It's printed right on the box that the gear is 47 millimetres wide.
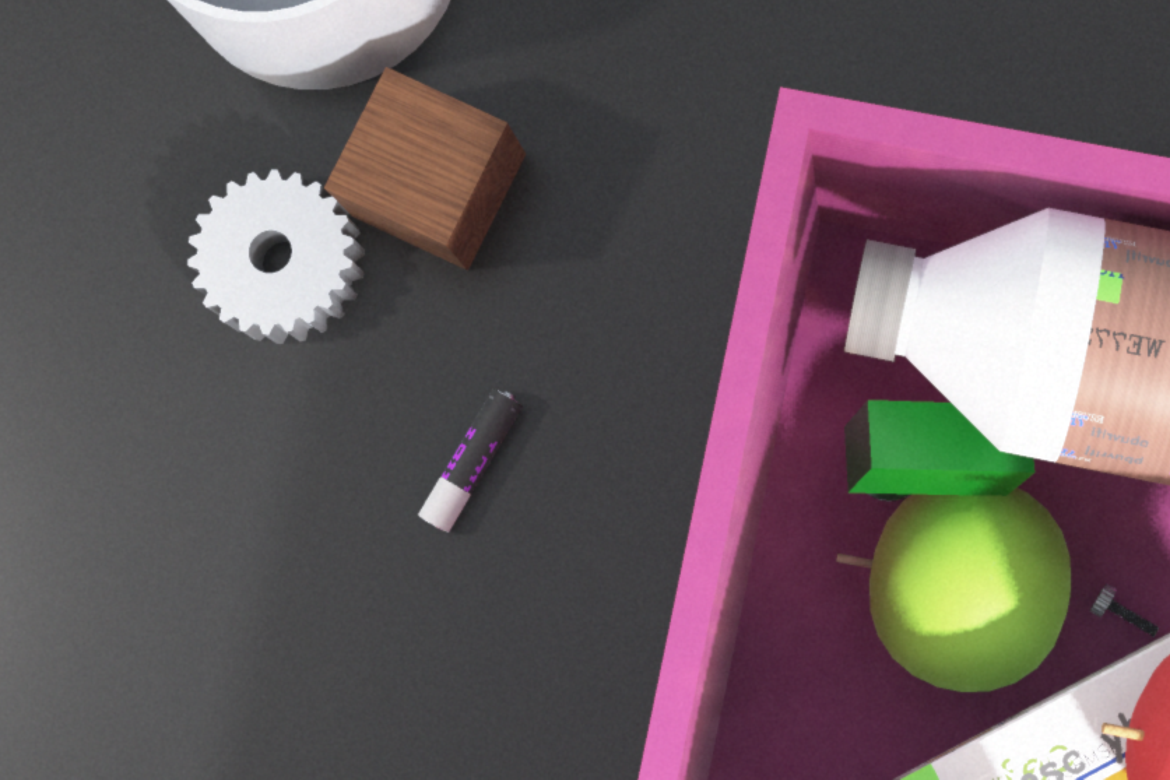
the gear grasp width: 47 millimetres.
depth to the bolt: 665 millimetres.
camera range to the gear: 688 millimetres.
